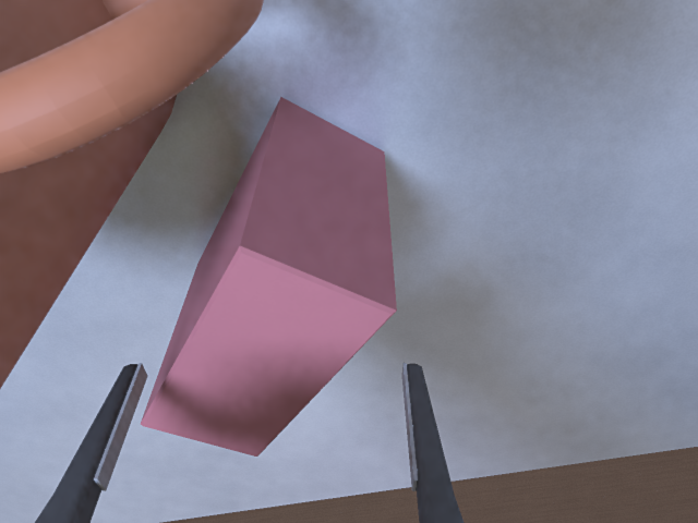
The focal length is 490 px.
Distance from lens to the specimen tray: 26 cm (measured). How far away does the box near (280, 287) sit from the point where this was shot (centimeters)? The box near (280, 287) sits 9.7 cm from the camera.
